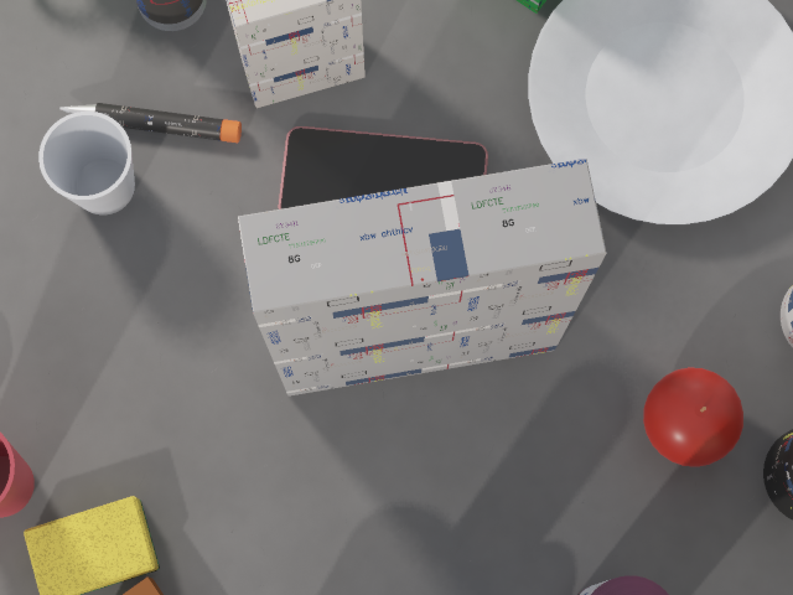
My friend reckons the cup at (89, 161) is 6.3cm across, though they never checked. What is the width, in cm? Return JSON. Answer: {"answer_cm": 7.8}
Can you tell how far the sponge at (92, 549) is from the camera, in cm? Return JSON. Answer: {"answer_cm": 115.7}
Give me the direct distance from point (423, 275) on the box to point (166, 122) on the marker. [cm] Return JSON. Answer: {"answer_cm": 39.9}
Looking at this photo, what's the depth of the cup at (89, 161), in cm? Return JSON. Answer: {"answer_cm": 124.2}
